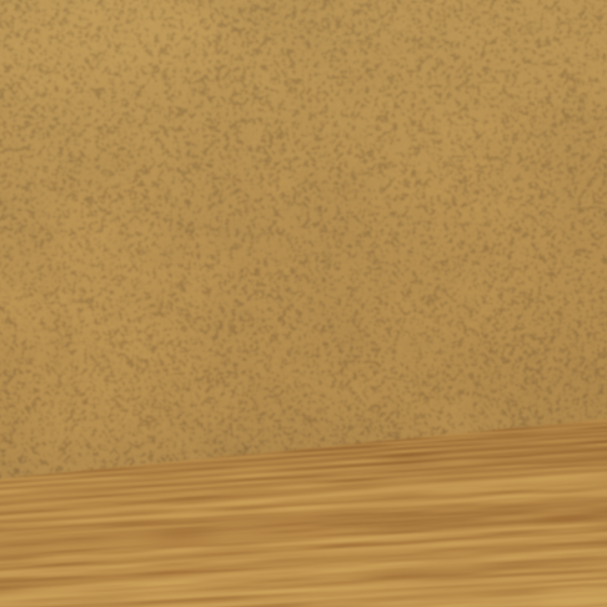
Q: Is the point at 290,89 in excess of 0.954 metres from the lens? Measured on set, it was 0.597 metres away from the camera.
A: nope
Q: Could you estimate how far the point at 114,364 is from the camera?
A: 0.617 metres
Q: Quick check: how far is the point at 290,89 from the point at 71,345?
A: 0.096 metres
